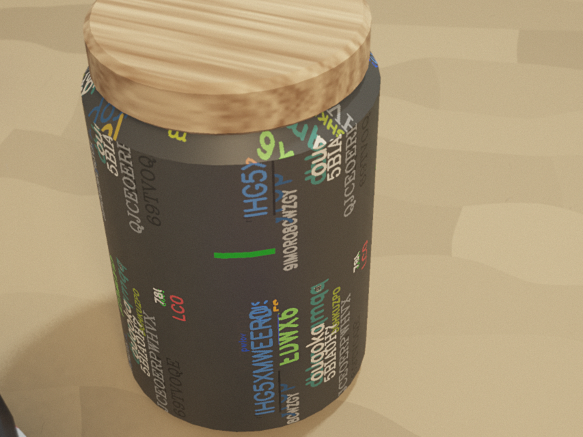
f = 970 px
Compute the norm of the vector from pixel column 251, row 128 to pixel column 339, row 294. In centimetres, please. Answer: 6.9 centimetres
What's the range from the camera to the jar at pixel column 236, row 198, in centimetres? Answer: 24.1 centimetres
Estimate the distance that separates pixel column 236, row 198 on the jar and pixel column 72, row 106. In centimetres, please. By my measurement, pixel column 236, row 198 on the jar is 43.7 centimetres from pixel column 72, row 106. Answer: 43.7 centimetres
